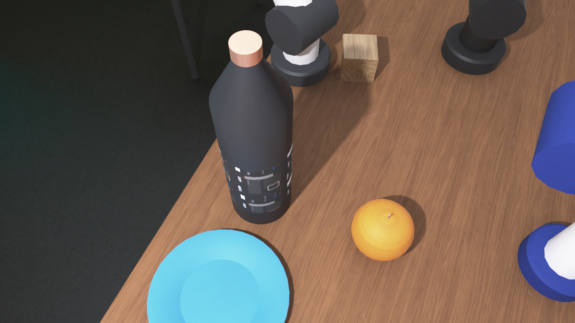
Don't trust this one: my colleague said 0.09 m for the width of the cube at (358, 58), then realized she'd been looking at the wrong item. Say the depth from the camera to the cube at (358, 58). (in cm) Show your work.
Real span ≈ 6.3 cm
Opposite edges: (339, 57), (378, 58)
Apparent span = √((378 − 339)² + (58 − 57)²) = 39 px
Focal length ≈ 450 px
Depth = focal length × real span / apparent span = 450 × 6.3 / 39 = 72.7 cm
